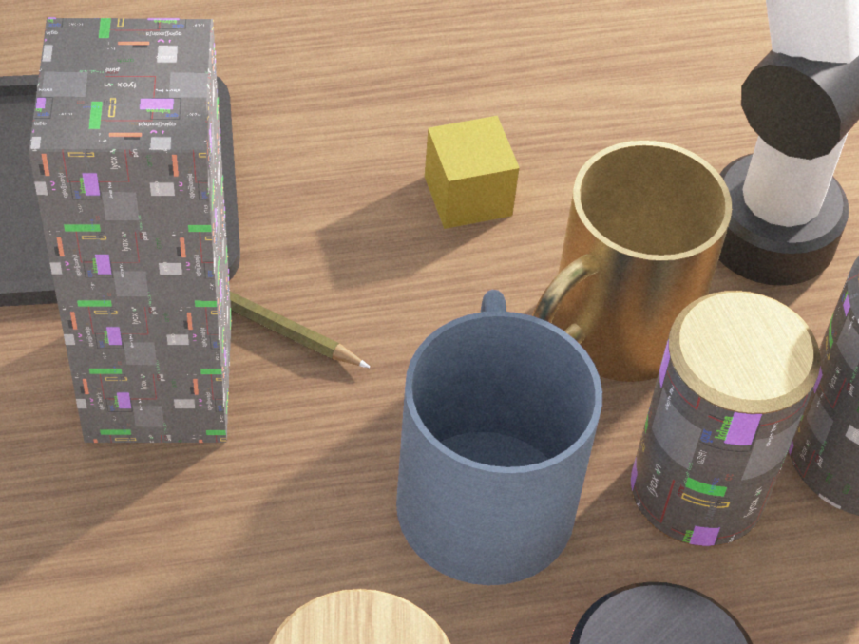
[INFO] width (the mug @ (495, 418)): 8.4 centimetres
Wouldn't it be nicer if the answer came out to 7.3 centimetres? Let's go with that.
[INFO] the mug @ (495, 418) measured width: 8.4 centimetres
